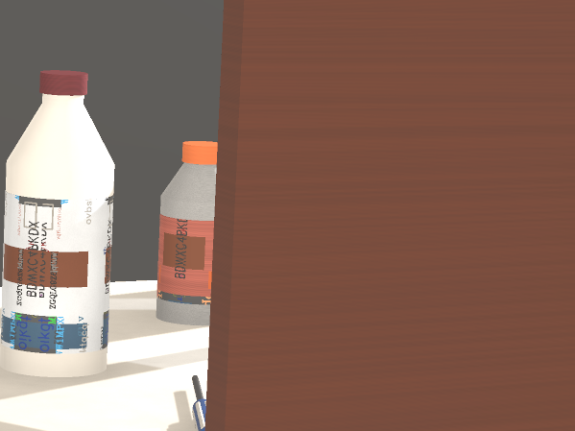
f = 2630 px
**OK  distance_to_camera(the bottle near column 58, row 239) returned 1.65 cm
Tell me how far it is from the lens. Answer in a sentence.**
It looks closer to 1.65 meters, so I'd double-check that 1.65 cm.

